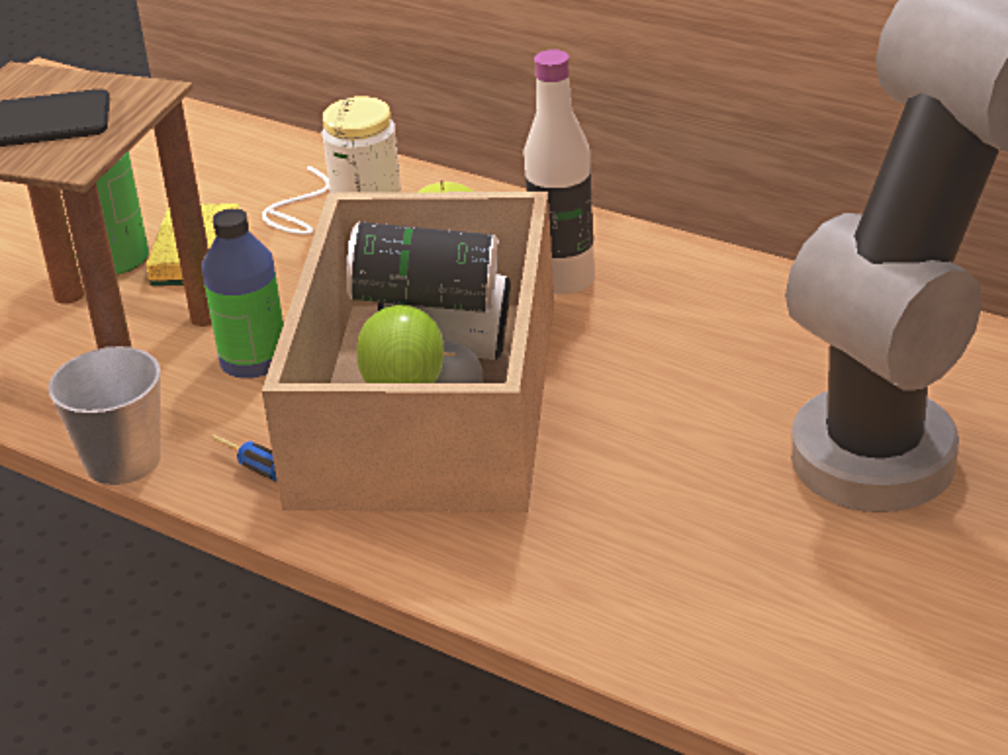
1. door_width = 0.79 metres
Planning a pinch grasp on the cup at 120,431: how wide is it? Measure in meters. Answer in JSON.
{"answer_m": 0.08}
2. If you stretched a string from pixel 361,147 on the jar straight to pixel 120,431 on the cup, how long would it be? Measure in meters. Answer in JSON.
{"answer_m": 0.42}
